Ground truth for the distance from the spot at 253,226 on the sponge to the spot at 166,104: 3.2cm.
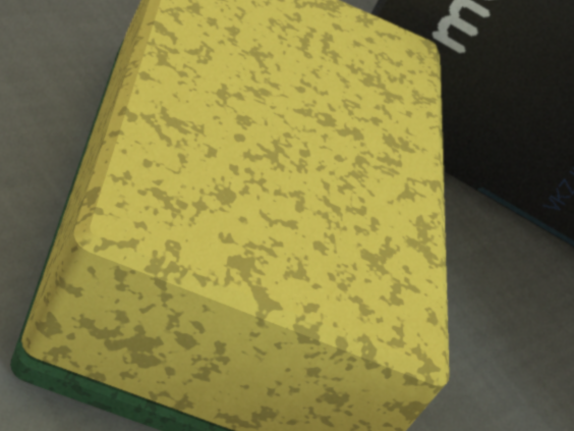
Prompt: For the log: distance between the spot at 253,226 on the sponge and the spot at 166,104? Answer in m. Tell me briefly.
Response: It comes to 0.032 m.

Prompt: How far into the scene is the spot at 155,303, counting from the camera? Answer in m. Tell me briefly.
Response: That's 0.21 m.

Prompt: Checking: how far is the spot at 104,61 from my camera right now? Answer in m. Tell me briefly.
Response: 0.303 m from the camera.

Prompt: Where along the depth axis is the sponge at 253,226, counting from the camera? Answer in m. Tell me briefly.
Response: The camera is 0.222 m from the sponge at 253,226.

